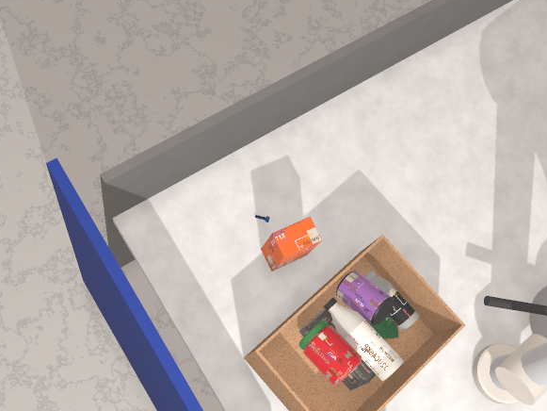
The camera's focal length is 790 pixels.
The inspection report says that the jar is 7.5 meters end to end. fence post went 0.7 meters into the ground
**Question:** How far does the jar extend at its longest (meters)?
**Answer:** That 7.5 meters doesn't fit this picture. I'd estimate 0.1 meters.

